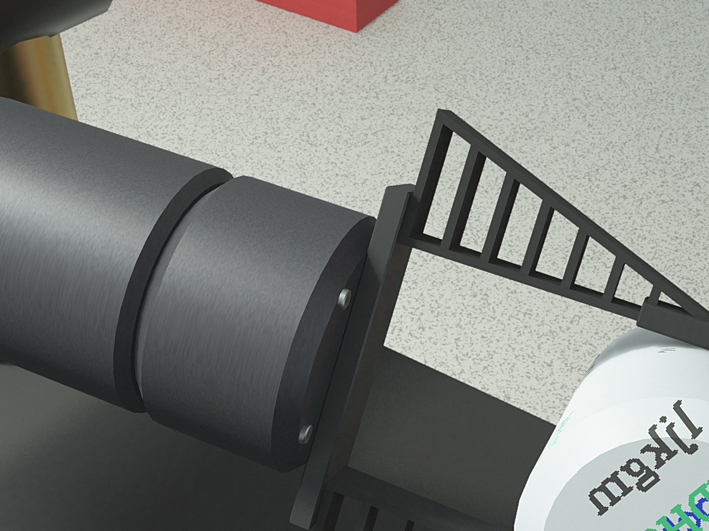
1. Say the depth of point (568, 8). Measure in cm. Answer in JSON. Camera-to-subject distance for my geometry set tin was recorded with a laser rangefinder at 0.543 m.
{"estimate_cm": 202}
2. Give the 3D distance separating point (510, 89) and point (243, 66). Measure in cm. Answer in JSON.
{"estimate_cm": 44}
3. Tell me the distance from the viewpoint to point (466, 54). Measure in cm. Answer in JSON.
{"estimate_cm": 191}
